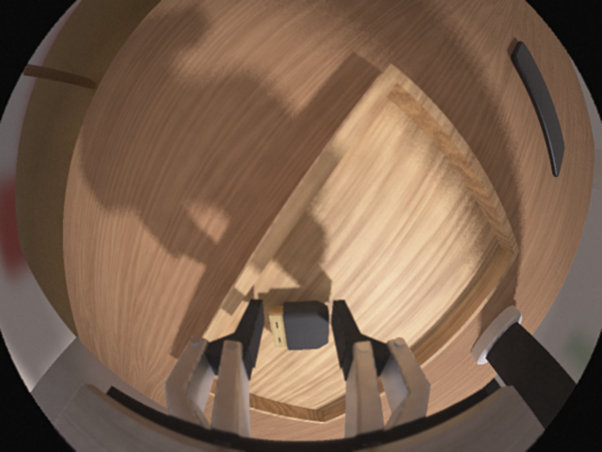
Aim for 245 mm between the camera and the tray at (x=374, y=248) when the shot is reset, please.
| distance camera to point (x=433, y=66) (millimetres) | 72 |
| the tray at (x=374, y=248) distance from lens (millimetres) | 98 |
